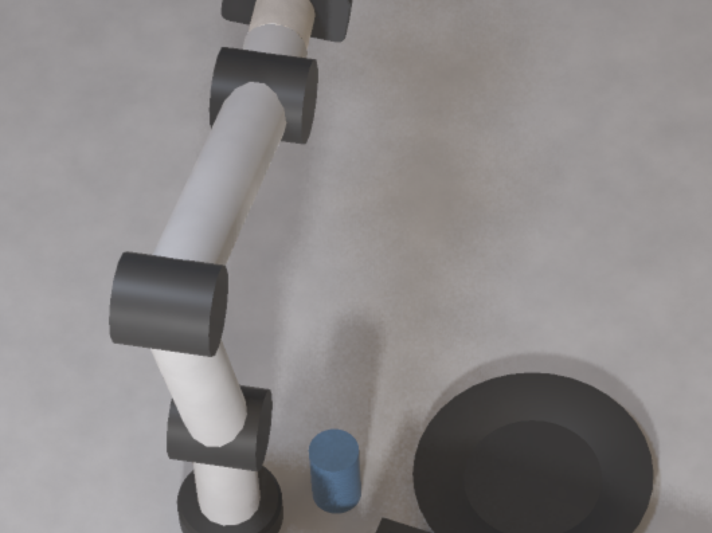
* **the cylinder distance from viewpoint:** 11.6 feet
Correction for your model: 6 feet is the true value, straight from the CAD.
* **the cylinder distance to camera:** 6 feet
